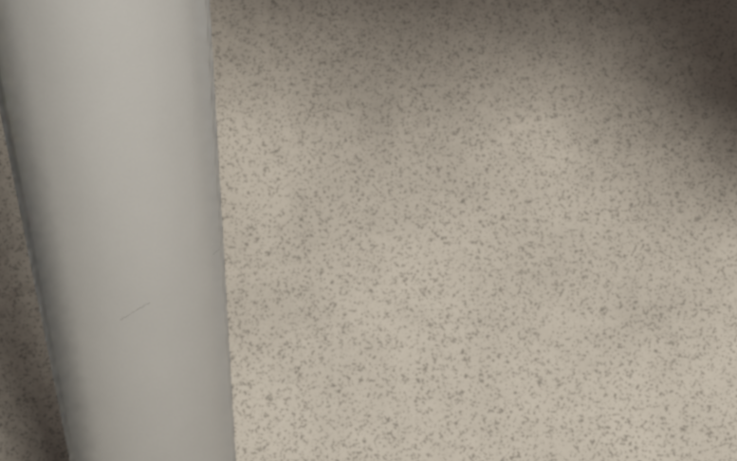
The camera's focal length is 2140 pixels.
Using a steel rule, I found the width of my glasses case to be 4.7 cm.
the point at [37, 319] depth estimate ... 86.9 cm
